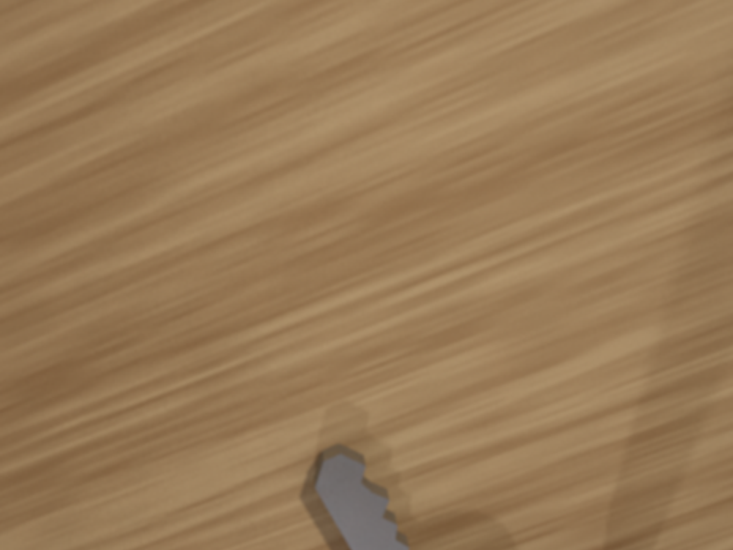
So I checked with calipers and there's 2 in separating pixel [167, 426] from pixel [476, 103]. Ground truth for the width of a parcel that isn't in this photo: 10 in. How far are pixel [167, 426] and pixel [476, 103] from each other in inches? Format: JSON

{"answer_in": 2}

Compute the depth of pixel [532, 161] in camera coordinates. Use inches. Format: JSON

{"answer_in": 4}

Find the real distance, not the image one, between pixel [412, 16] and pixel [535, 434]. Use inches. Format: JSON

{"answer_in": 2}

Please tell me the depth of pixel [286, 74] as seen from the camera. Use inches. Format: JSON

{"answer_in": 4}

